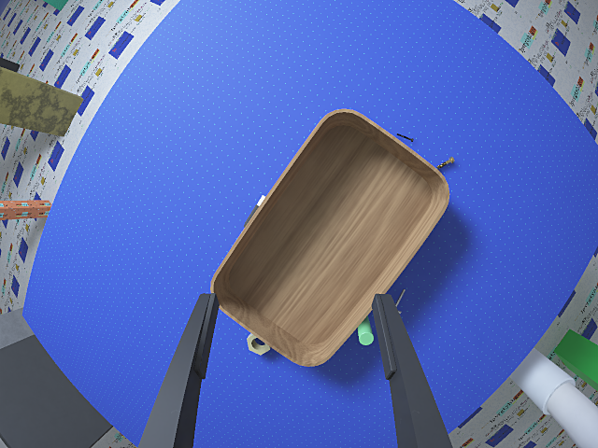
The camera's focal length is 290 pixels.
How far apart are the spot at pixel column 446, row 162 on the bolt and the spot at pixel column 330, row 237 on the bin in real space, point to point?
They're about 0.189 meters apart.
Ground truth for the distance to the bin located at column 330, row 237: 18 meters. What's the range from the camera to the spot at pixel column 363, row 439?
About 0.397 meters.
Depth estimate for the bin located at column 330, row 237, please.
About 0.382 meters, going by the photo. Is 18 meters a typo?
